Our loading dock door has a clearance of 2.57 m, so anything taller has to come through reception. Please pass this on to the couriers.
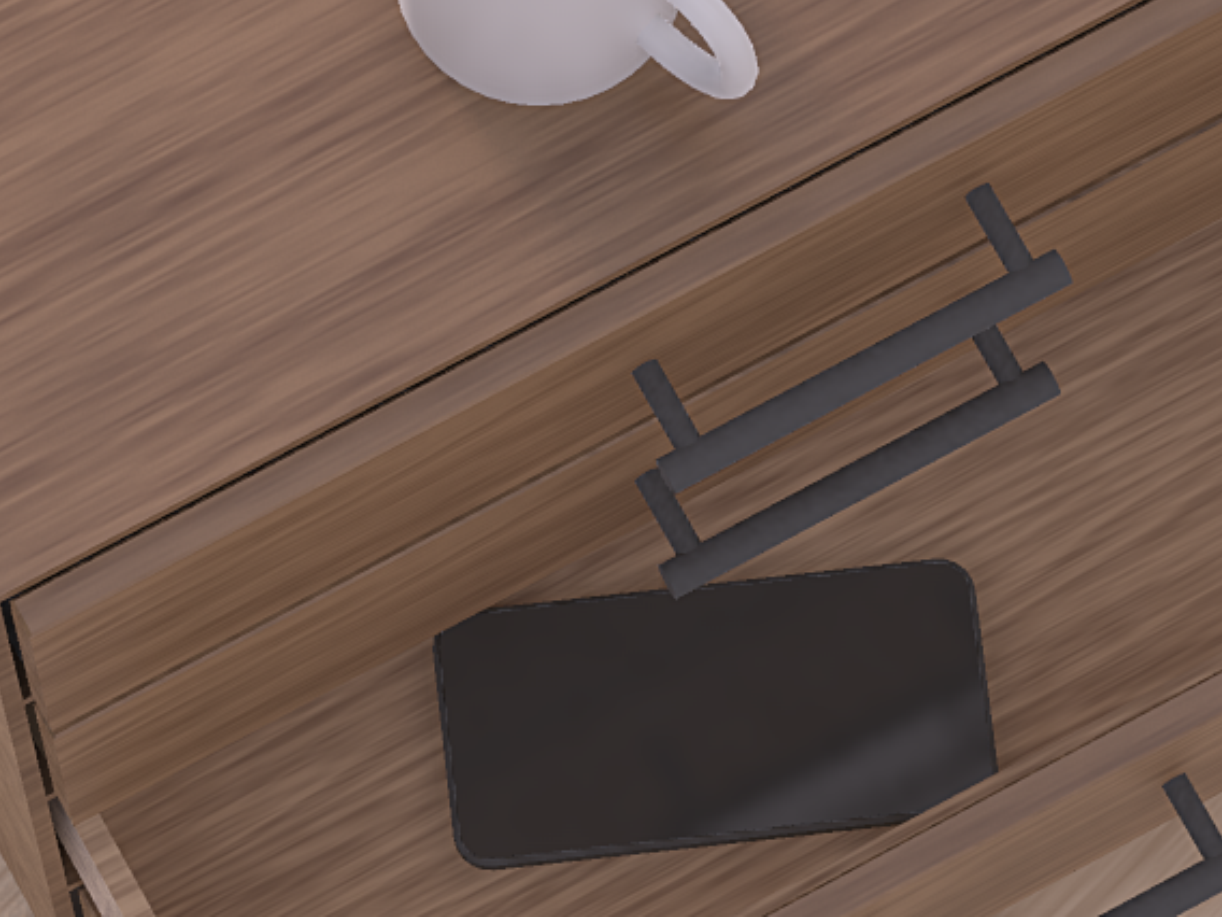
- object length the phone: 0.16 m
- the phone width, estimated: 0.08 m
